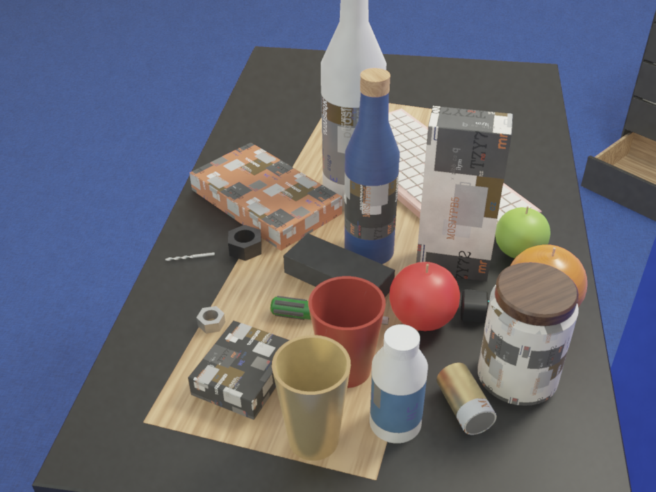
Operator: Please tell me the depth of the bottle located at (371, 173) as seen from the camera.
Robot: about 81.5 centimetres
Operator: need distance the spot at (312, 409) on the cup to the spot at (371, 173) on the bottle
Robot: about 28.4 centimetres
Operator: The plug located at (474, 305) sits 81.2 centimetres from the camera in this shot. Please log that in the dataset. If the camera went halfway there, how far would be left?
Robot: 40.6 centimetres
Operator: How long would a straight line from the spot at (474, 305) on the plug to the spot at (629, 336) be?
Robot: about 94.9 centimetres
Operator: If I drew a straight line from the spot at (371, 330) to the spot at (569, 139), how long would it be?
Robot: about 56.2 centimetres
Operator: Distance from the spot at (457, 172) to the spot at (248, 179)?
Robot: about 30.6 centimetres
